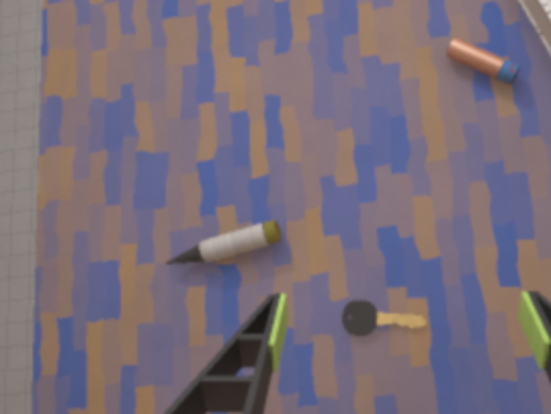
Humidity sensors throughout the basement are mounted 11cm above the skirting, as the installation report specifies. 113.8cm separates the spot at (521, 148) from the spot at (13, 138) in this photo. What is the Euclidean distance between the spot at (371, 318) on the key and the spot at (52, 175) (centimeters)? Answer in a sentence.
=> Taking depth into account, the spot at (371, 318) on the key and the spot at (52, 175) are 21.3 centimeters apart.
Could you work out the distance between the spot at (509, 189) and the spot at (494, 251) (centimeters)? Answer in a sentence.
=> The 3D distance between the spot at (509, 189) and the spot at (494, 251) comes to 3.3 centimeters.
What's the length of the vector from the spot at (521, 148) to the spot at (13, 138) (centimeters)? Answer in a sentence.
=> The 3D distance between the spot at (521, 148) and the spot at (13, 138) comes to 113.8 centimeters.
